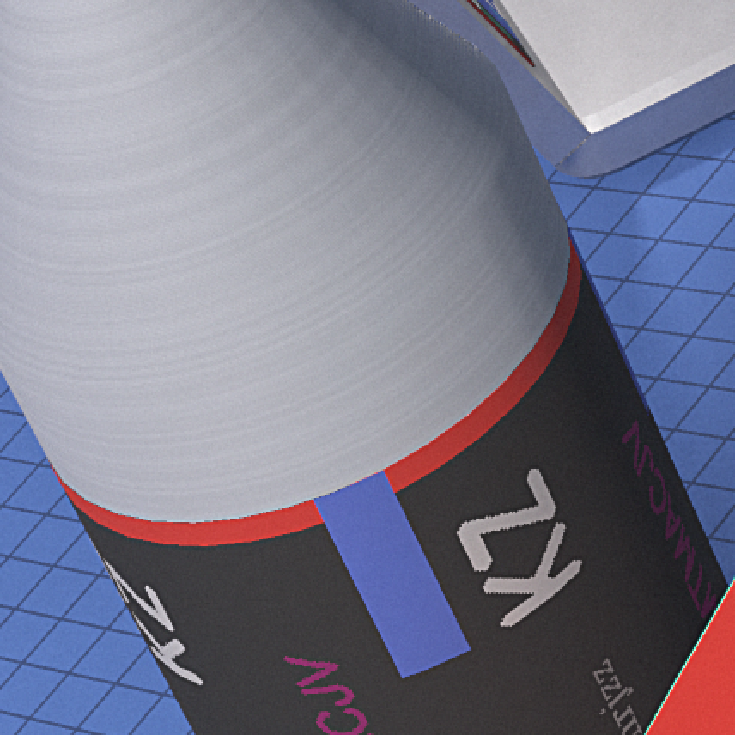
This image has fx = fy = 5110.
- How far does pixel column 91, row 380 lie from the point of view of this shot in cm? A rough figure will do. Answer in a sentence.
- It's roughly 57 cm from the lens.
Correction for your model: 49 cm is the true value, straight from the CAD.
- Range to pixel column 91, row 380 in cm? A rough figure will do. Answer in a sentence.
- The depth is 49 cm.
